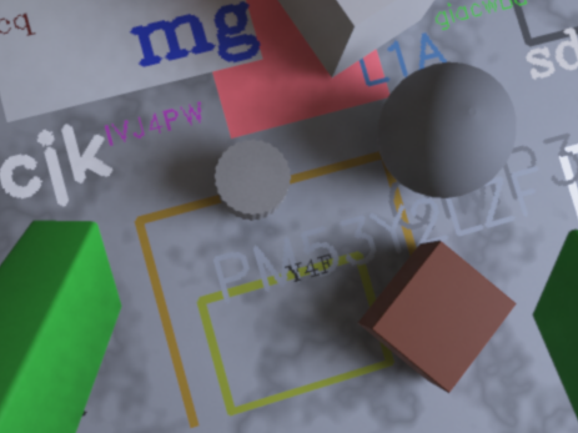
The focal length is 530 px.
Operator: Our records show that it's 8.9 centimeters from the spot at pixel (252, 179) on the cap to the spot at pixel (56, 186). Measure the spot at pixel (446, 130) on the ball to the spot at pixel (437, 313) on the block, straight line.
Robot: 7.4 centimeters
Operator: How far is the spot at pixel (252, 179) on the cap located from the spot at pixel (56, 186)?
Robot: 8.9 centimeters
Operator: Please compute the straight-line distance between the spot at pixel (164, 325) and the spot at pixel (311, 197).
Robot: 8.6 centimeters
